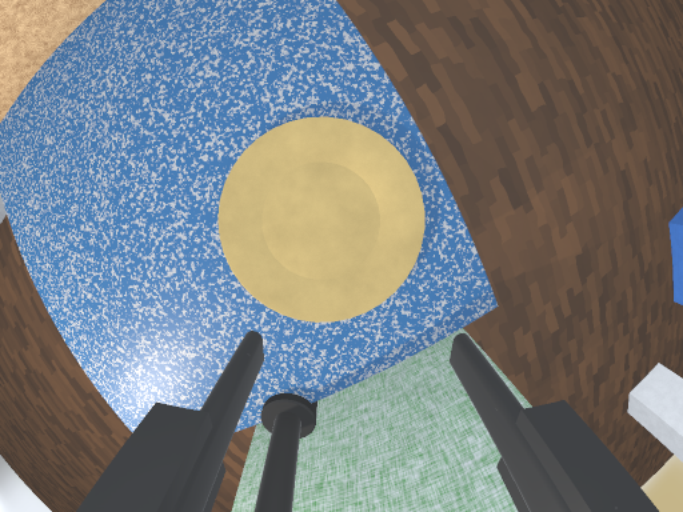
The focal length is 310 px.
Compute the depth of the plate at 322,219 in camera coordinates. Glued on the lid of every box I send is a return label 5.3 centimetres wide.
40 centimetres
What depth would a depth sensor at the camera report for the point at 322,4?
34.1 centimetres
